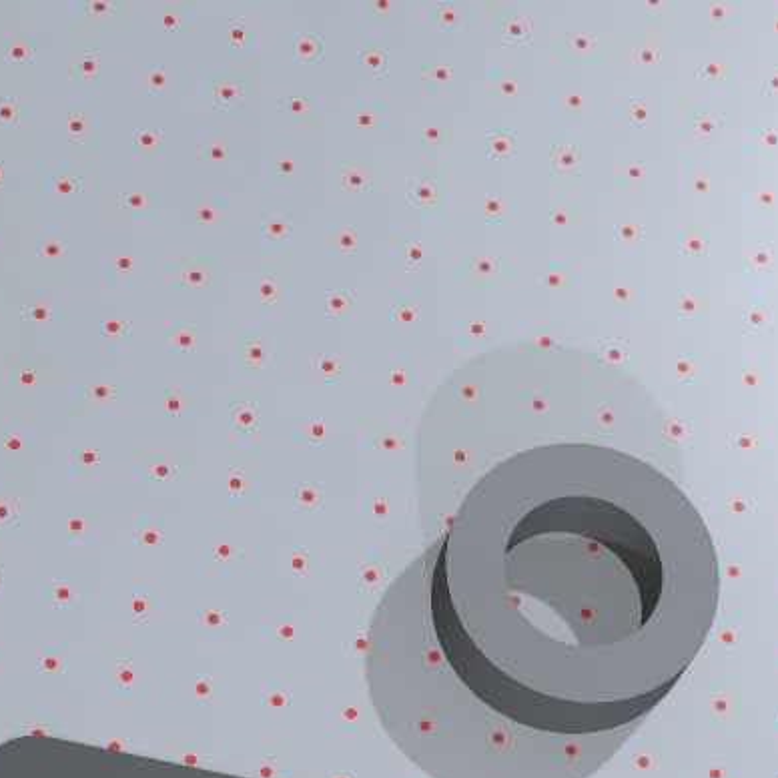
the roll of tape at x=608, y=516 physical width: 5 cm.
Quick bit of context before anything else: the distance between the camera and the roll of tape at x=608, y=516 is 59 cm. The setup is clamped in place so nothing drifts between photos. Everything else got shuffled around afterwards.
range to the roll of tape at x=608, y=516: 59 cm.
